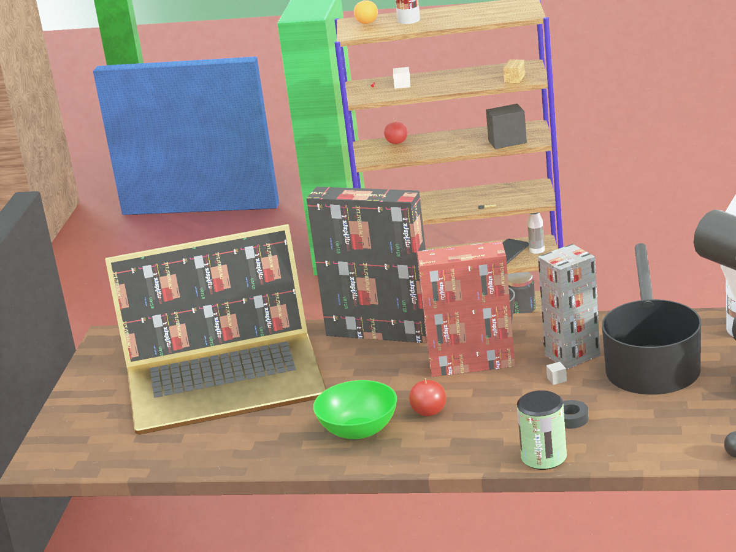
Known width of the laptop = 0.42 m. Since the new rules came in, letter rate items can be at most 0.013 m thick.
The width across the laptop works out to 0.42 m.
